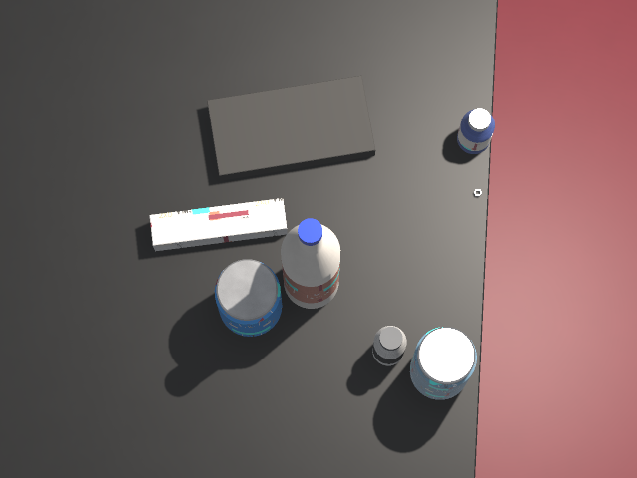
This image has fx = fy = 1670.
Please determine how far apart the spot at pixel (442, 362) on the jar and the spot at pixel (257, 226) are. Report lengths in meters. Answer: 0.33m
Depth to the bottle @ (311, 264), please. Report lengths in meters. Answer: 2.08m
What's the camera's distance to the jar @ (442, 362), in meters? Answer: 2.13m
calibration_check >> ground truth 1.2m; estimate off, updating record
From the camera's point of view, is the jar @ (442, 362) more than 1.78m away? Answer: no
